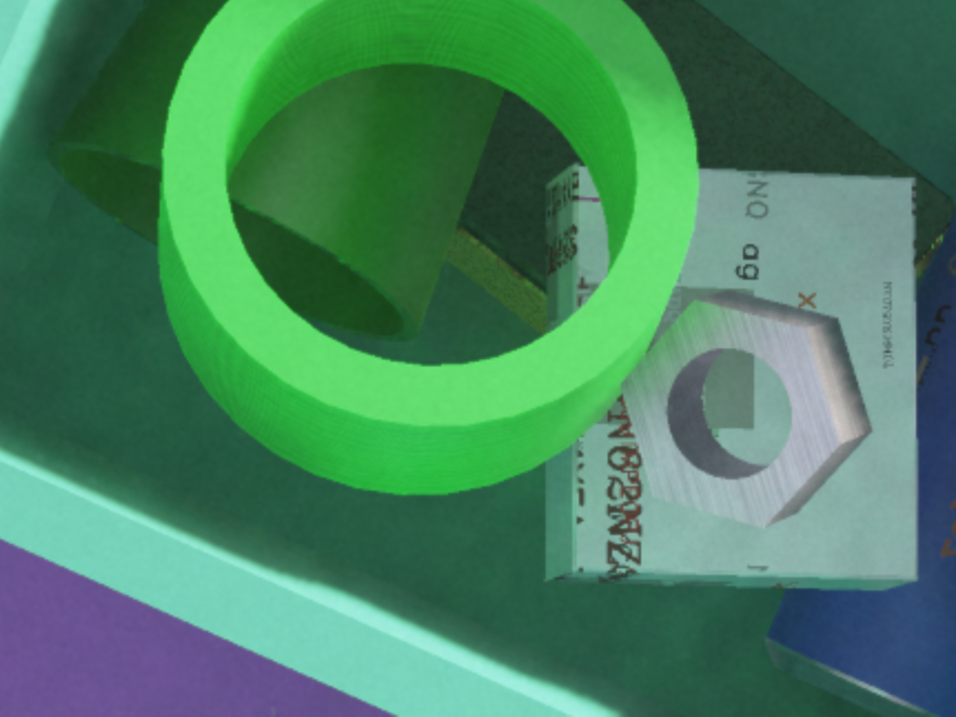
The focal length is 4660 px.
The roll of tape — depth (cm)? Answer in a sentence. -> The camera is separated from the roll of tape by 88.9 centimeters.
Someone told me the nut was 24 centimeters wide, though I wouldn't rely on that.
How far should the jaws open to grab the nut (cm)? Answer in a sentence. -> For the nut, the width is 4.3 centimeters.
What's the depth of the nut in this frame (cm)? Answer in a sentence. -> The z-distance from the camera to the nut is 87.9 centimeters.
